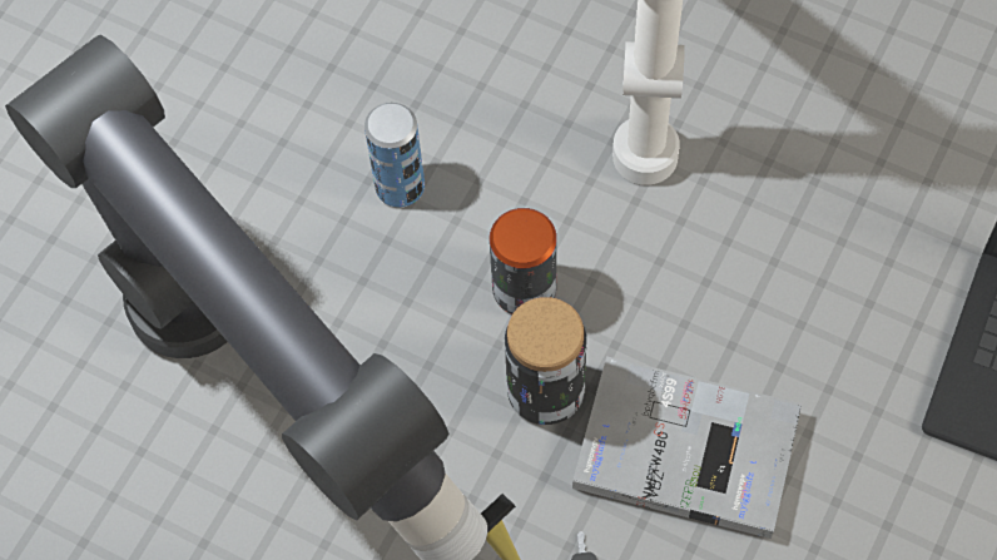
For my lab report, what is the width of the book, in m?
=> 0.14
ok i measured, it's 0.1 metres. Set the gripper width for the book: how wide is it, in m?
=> 0.1
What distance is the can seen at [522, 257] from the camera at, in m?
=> 1.29
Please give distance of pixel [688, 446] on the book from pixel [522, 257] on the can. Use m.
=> 0.18
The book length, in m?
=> 0.14
